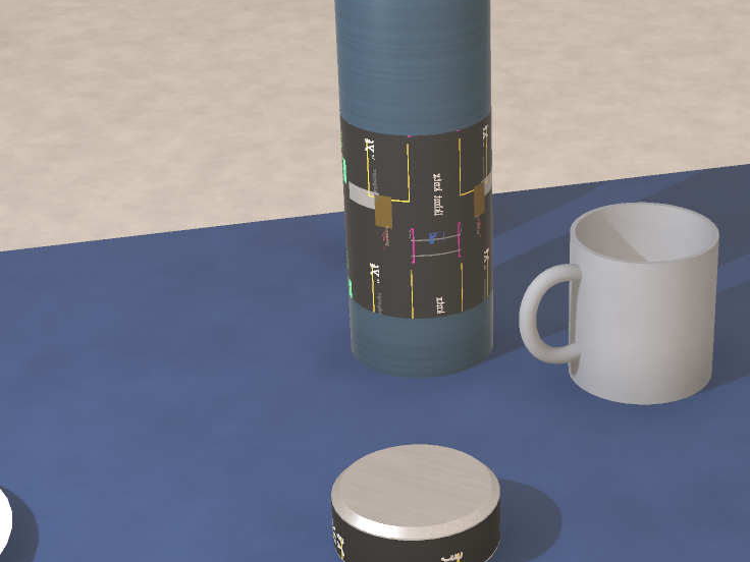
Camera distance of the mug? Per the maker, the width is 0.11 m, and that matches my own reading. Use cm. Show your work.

Physical size ≈ 11.0 cm, as given
Endpoints: (524, 296), (714, 307)
Apparent size = √((714 - 524)² + (307 - 296)²) = 190 px
Focal length ≈ 1800 px
Distance from the camera = focal length · physical size / apparent size = 1800 · 11.0 / 190 = 104.2 cm
